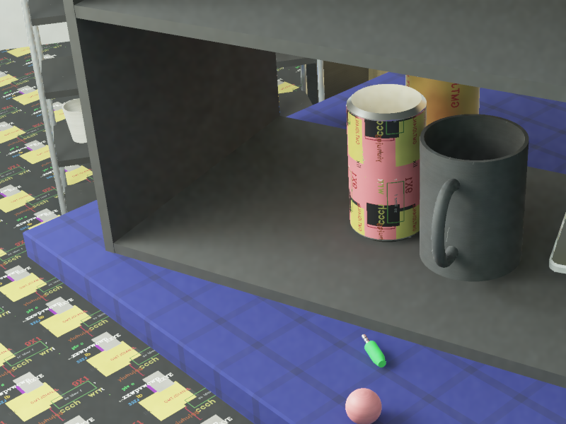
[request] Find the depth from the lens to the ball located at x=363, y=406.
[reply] ~0.727 m.
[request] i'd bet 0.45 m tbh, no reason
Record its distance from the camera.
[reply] ~0.727 m.
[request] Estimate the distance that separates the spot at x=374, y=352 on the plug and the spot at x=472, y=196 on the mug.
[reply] ~0.143 m.
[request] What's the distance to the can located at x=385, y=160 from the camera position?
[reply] ~0.878 m.
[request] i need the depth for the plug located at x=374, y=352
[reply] ~0.796 m.
